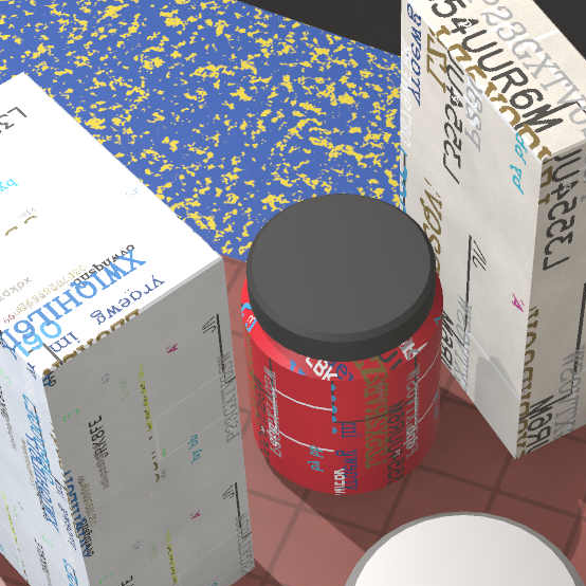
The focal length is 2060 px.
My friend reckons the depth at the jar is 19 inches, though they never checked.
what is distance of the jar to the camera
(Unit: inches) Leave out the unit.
26.6

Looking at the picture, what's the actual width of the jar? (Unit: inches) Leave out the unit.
2.7

